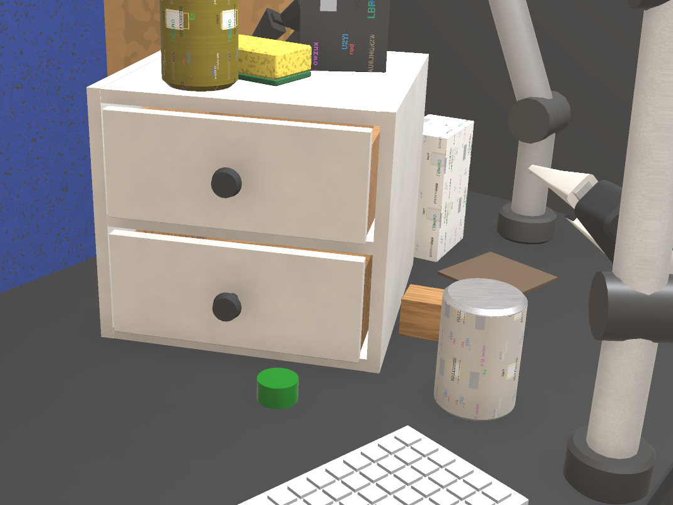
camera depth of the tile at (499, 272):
117cm.
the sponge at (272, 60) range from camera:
91cm.
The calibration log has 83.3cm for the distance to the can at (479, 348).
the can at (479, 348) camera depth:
83.3cm.
